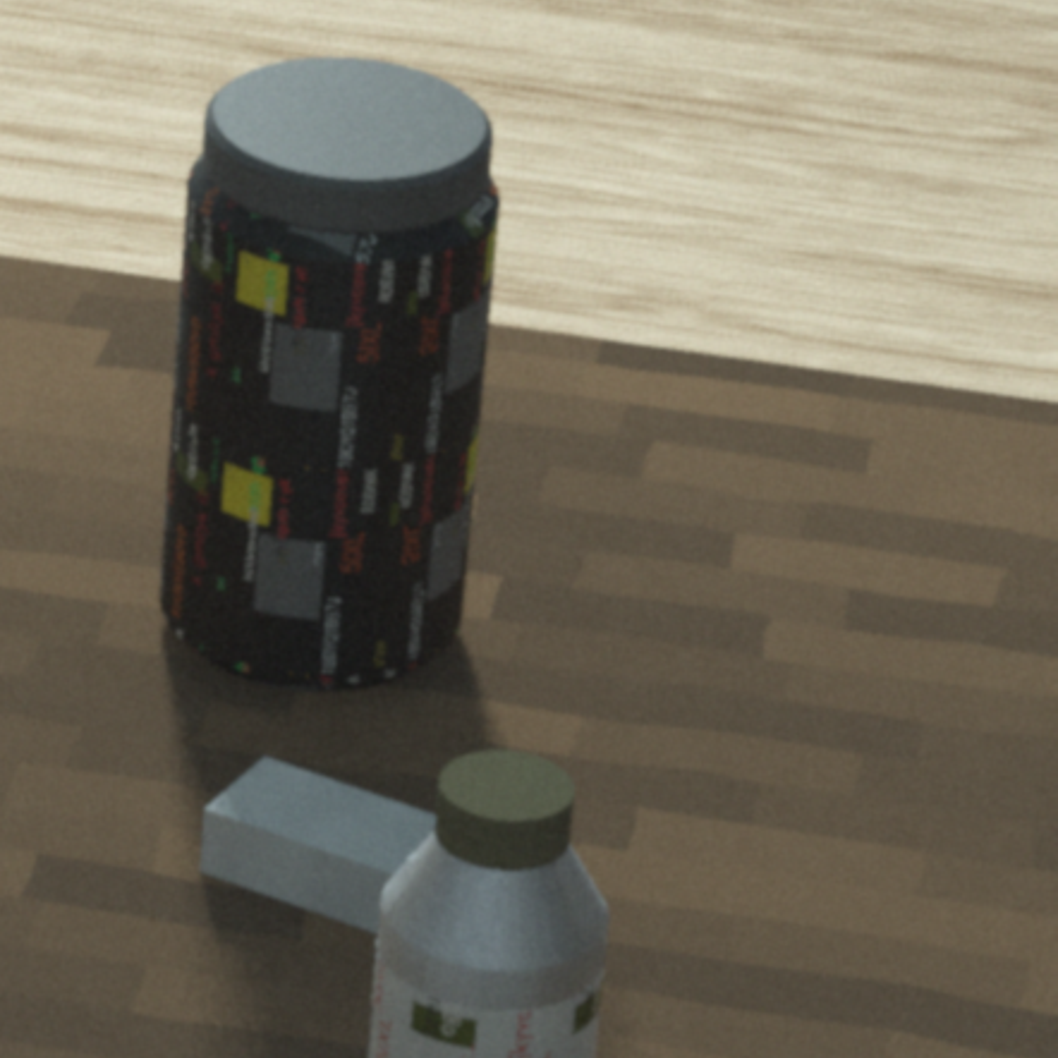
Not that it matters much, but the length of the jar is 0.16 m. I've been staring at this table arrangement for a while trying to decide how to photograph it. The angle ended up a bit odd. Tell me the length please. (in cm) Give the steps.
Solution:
Actual span: about 16.0 cm (your figure)
So the length is 16.0 cm.
